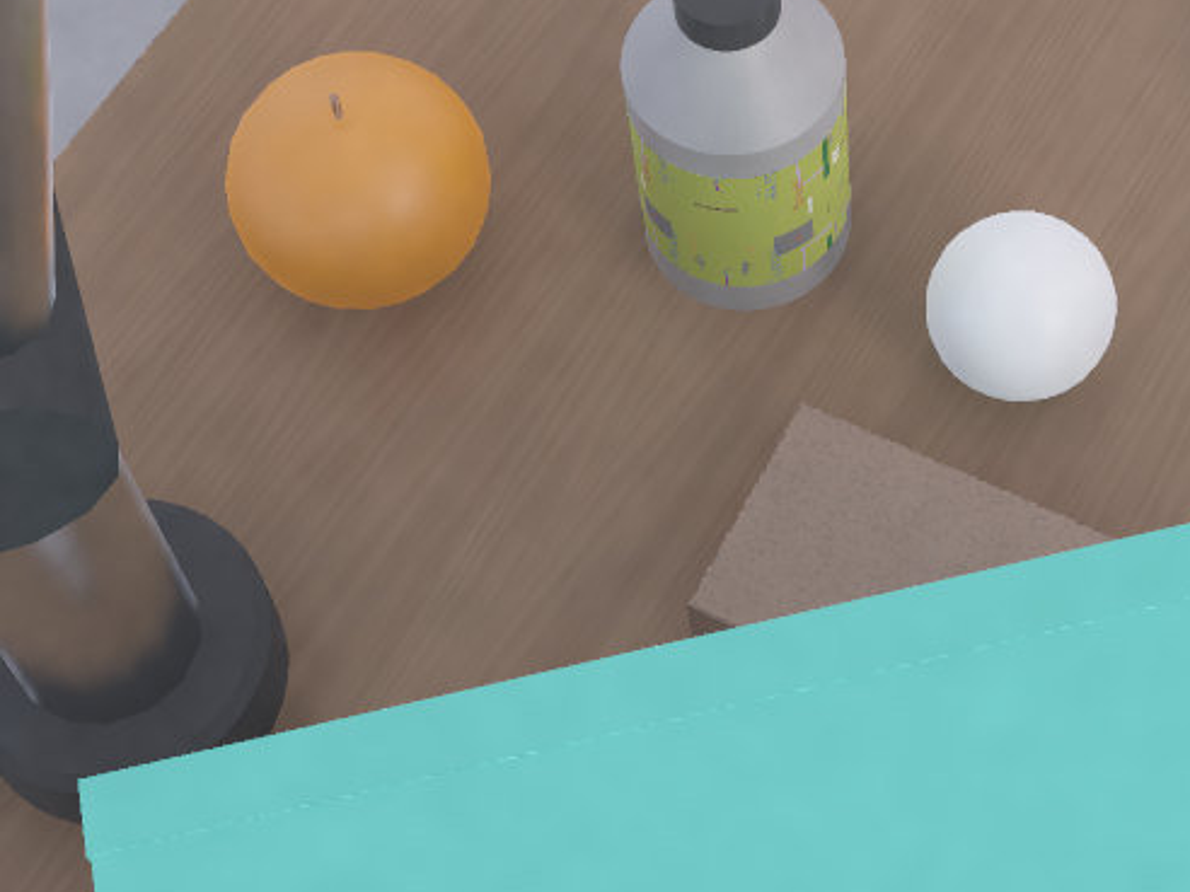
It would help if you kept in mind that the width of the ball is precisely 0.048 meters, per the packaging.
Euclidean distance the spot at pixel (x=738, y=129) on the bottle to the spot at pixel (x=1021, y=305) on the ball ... 0.085 meters.
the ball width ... 0.048 meters.
